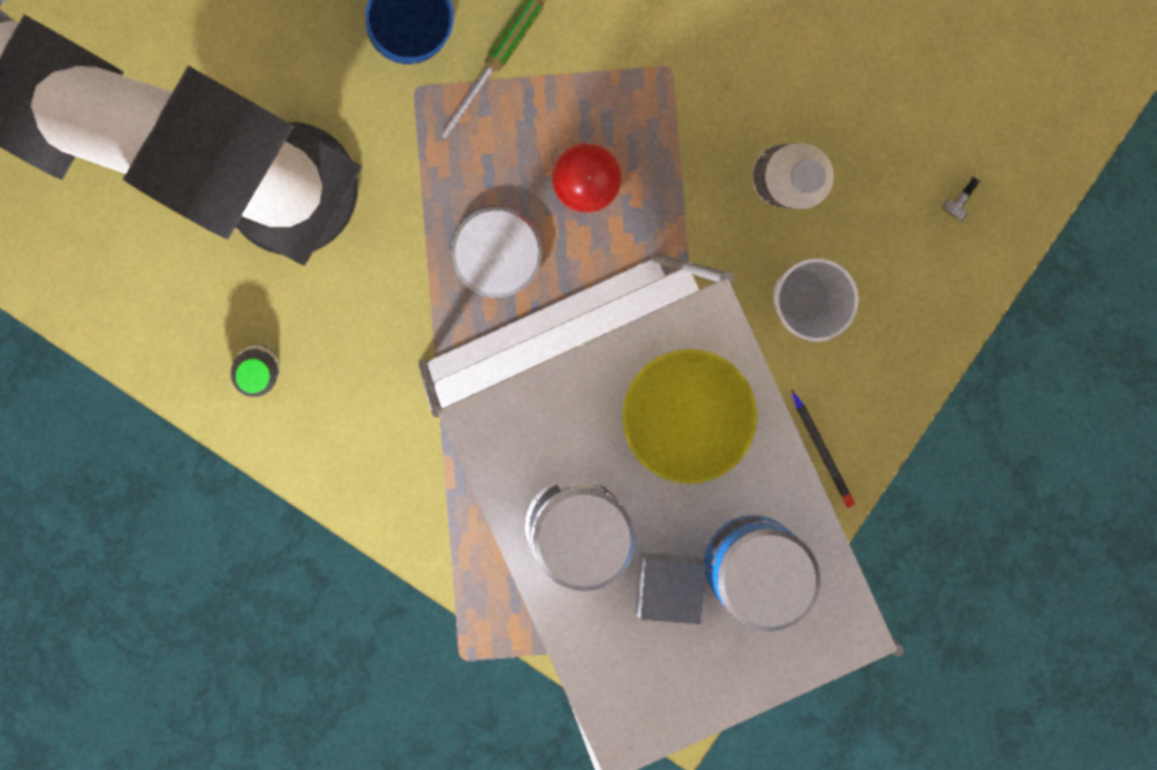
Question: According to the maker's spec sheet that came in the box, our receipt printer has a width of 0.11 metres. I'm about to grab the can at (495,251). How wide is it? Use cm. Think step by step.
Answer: Depth ≈ 315.8 cm
Opposite edges: (450, 252), (541, 252)
Apparent span = 541 - 450 = 91 px
Focal length ≈ 3390 px
Real span = depth · apparent span / focal length = 315.8 · 91 / 3390 = 8.5 cm
